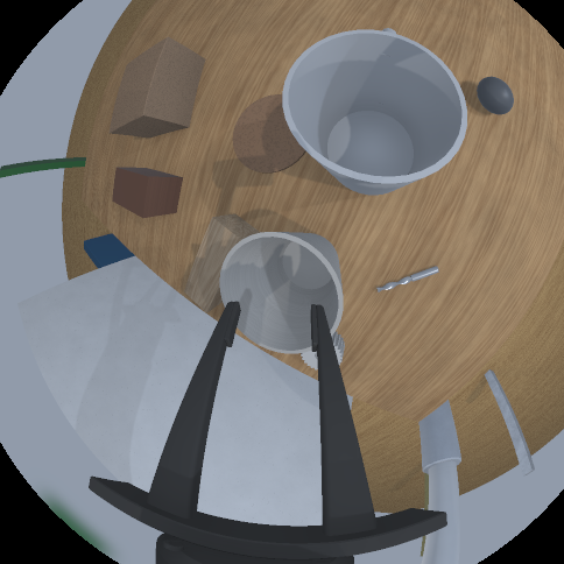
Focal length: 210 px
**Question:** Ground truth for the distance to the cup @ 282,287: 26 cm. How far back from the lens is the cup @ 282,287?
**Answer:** It's 26 cm.

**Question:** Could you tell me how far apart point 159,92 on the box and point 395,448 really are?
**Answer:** I get 287.5 cm.

